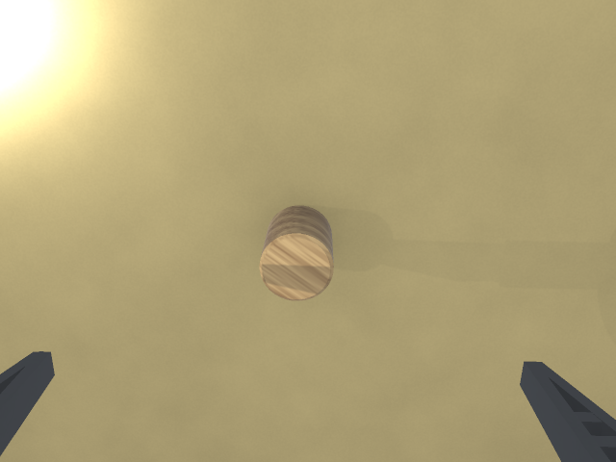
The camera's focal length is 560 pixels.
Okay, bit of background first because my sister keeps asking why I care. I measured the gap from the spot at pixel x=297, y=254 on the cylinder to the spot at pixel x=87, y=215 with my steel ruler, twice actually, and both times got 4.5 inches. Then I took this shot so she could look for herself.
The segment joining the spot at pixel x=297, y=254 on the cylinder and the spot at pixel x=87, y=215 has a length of 4.5 inches.
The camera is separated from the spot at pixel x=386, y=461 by 12.8 inches.
